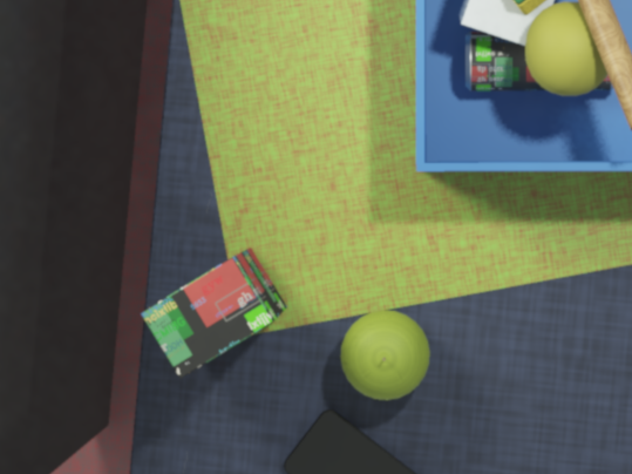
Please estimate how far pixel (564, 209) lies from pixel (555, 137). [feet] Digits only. 0.2
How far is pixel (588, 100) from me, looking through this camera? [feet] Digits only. 7.2
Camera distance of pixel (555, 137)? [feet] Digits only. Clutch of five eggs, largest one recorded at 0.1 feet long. 7.2
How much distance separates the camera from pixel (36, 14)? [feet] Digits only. 7.5
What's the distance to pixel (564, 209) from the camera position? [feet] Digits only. 7.2
